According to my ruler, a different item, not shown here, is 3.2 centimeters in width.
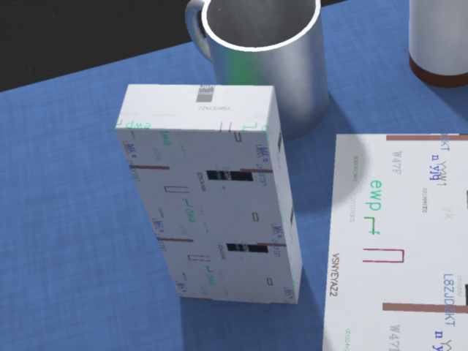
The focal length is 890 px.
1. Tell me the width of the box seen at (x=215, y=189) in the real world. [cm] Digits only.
9.1
